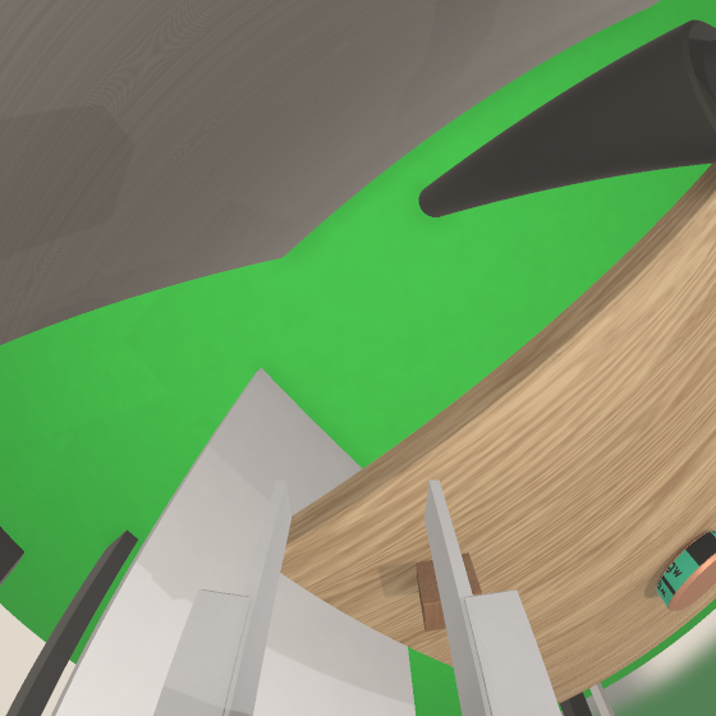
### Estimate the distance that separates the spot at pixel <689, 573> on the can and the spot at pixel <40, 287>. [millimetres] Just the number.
508

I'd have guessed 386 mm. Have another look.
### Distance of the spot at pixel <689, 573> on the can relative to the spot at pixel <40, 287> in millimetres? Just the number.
508

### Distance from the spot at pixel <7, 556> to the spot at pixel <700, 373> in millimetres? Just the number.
2839

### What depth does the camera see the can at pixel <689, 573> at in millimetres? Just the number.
191

